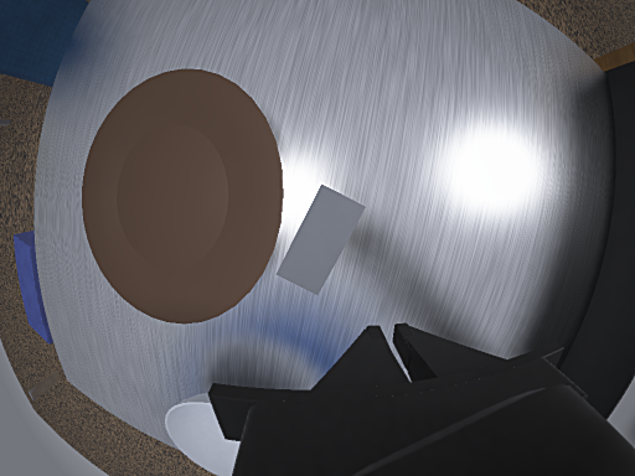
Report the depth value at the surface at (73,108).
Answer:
~0.215 metres
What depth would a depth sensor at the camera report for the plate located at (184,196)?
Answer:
~0.225 metres
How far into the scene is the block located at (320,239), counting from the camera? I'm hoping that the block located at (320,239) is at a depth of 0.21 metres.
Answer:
~0.196 metres
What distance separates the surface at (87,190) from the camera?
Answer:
~0.214 metres
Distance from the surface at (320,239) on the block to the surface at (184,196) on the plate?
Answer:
~0.144 metres
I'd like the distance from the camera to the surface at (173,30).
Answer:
~0.196 metres
